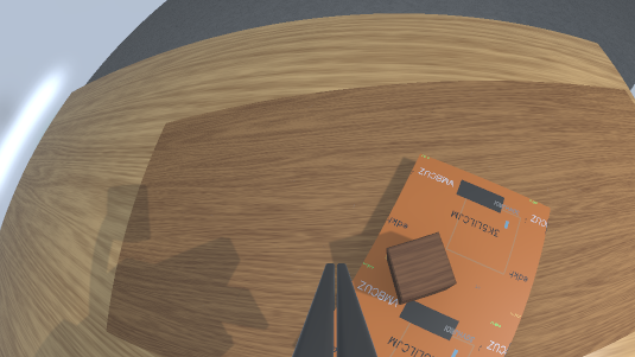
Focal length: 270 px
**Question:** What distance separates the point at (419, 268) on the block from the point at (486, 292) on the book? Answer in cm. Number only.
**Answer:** 6.2

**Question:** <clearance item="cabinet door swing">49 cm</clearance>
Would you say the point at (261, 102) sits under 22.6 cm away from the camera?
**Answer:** no

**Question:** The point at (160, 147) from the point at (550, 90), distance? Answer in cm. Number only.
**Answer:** 50.7

